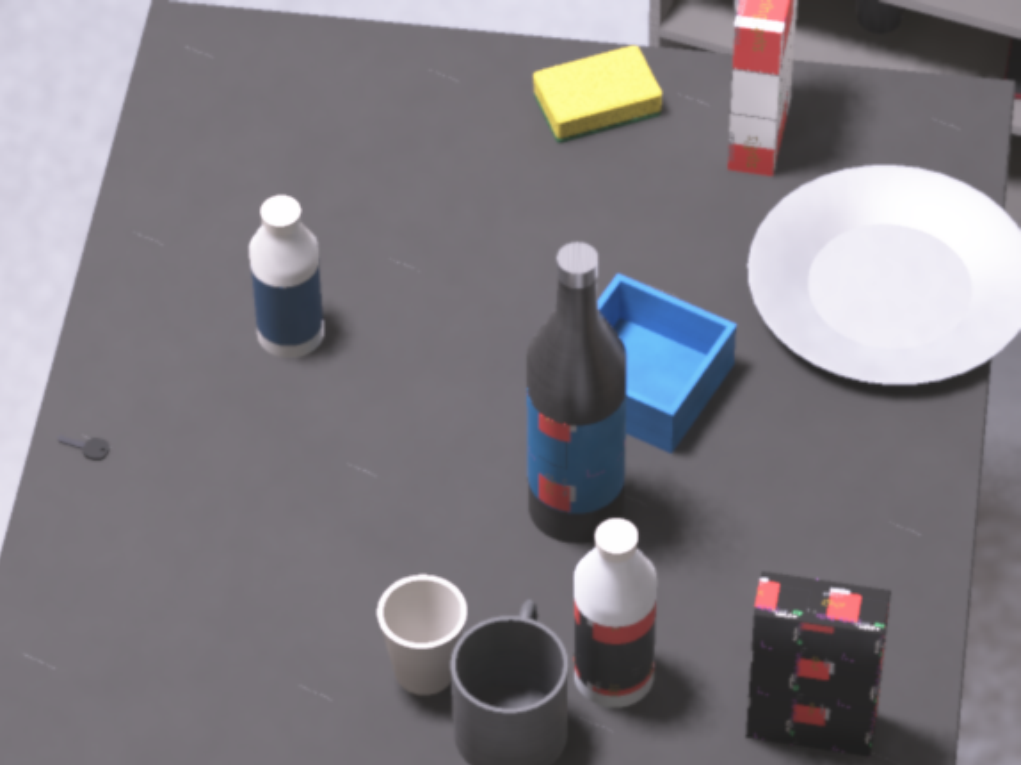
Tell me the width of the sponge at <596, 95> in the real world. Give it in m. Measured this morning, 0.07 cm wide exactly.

That 0.07 cm doesn't fit this picture. I'd estimate 0.07 m.

